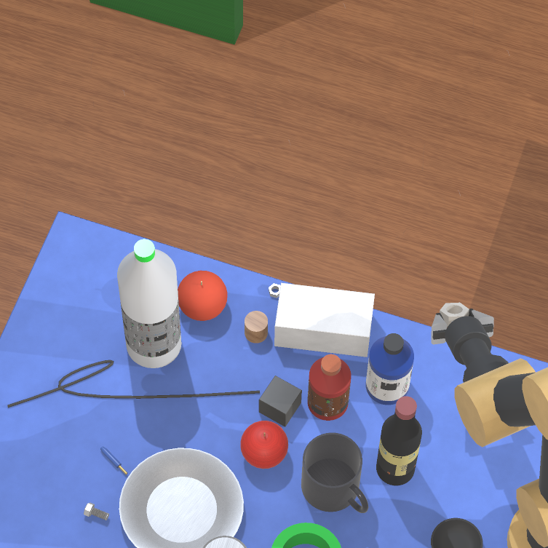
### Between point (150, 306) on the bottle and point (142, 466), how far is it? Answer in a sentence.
The distance from point (150, 306) on the bottle to point (142, 466) is 0.9 ft.

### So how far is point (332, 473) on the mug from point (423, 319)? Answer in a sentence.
Measured point to point, point (332, 473) on the mug and point (423, 319) are 3.2 ft apart.

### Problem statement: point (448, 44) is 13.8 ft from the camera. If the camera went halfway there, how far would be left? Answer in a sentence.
That comes to 6.9 ft.

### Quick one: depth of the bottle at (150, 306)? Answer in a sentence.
The bottle at (150, 306) is at a depth of 9.3 ft.

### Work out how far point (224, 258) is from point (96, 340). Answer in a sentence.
The distance from point (224, 258) to point (96, 340) is 3 ft.

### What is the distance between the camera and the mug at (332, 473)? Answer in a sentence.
The mug at (332, 473) sits 9.6 ft from the camera.

